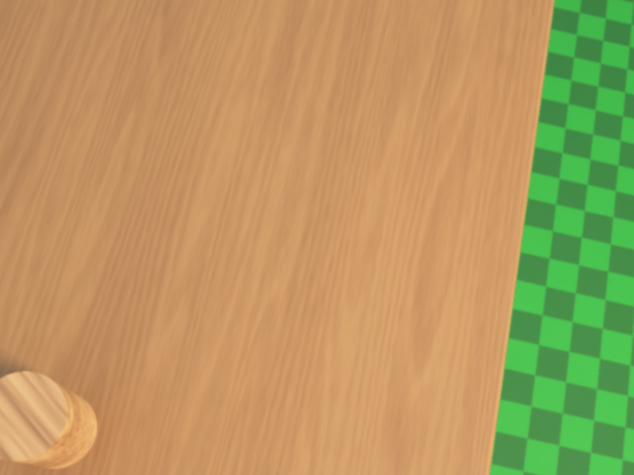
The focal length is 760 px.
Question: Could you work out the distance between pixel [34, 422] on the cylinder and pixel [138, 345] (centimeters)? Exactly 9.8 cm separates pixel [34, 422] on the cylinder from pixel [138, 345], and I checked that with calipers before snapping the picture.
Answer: 9.8 cm

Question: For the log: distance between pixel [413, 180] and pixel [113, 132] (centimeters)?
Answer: about 20.9 cm

